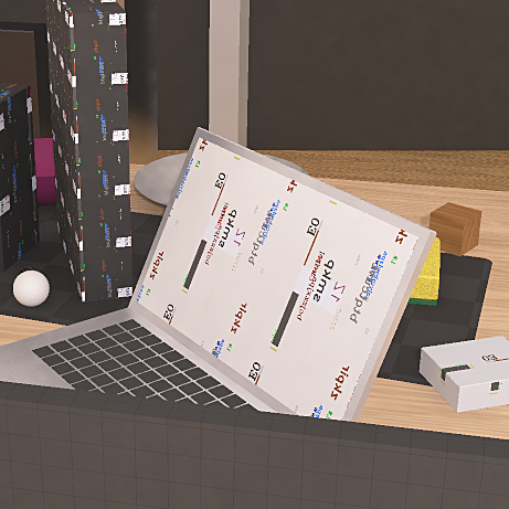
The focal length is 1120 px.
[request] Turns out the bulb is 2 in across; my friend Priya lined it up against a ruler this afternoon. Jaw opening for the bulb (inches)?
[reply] 2 in
